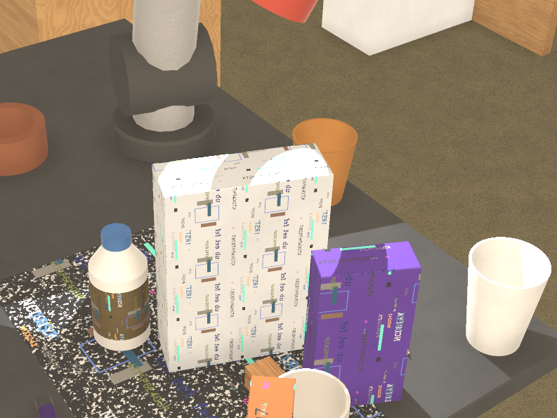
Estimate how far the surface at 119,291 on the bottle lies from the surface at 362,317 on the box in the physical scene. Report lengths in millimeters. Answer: 248 millimeters
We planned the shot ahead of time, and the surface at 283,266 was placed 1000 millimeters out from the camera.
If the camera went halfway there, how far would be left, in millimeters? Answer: 500 millimeters
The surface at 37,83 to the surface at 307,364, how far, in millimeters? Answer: 687 millimeters
